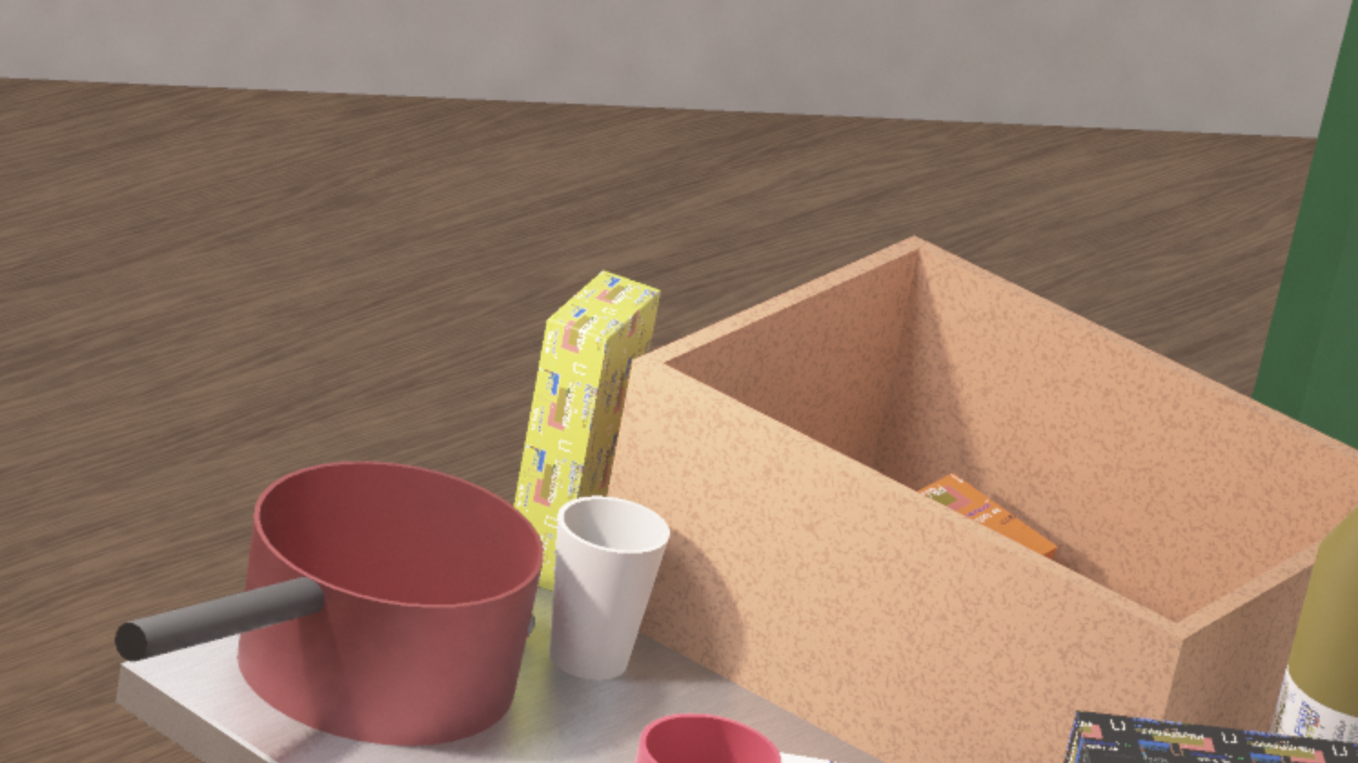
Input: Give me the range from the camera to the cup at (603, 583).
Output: 3.3 m
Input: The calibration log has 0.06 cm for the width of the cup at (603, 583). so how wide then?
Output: That 0.06 cm doesn't fit this picture. I'd estimate 0.06 m.
